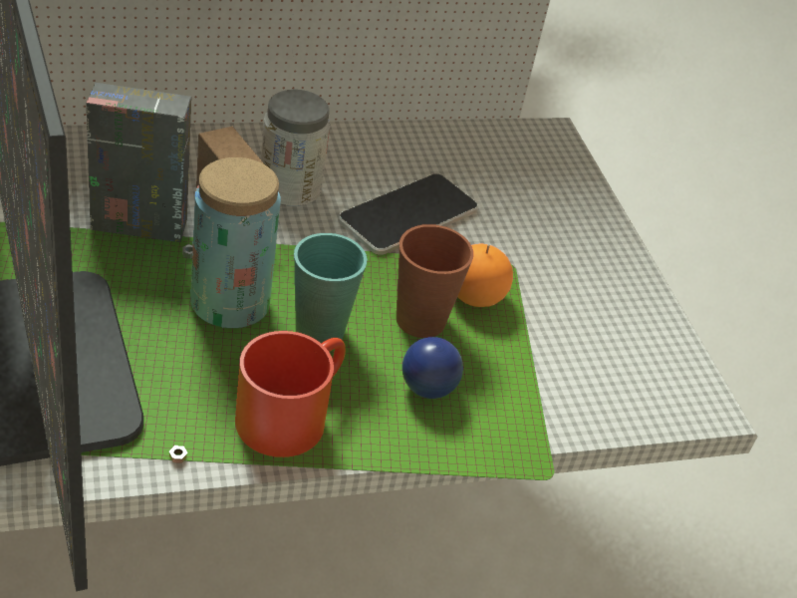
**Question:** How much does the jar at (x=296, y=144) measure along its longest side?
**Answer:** Around 12.4cm.

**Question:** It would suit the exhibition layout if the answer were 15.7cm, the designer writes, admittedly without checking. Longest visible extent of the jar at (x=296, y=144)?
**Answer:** Around 12.4cm.

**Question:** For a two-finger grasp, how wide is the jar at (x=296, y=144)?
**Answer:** Around 6.7cm.

